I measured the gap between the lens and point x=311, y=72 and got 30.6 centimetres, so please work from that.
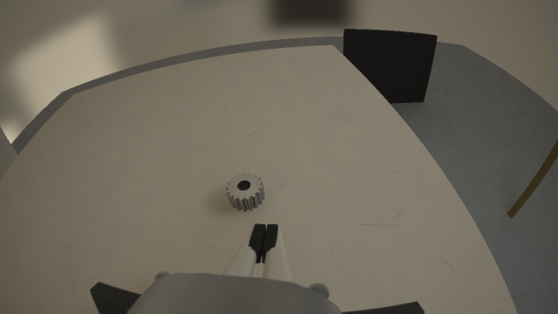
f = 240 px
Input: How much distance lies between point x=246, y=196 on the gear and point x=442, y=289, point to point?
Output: 12.7 centimetres
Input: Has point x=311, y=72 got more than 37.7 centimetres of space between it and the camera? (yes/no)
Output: no
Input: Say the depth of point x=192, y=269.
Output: 12.1 centimetres
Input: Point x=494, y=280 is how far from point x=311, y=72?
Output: 29.7 centimetres
